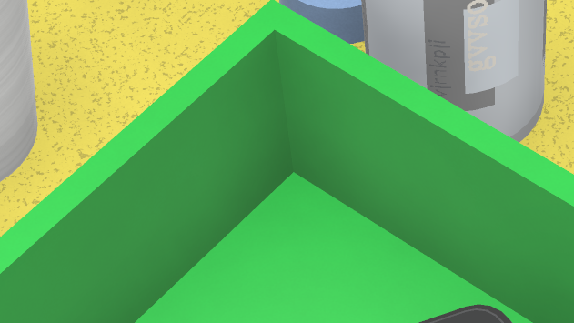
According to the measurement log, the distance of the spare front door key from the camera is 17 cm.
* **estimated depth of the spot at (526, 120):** 65.1 cm
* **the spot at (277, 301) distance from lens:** 62.7 cm
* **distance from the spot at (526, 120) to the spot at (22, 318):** 18.8 cm
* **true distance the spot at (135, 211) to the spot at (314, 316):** 7.2 cm
